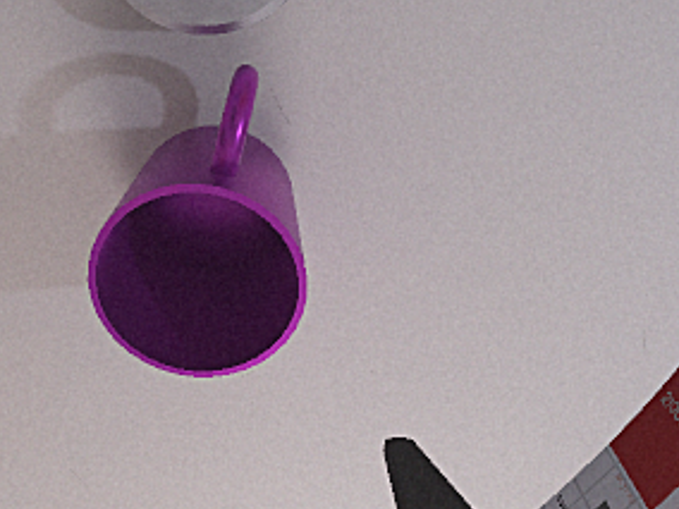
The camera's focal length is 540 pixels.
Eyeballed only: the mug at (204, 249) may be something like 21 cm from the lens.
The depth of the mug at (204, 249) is 27.1 cm.
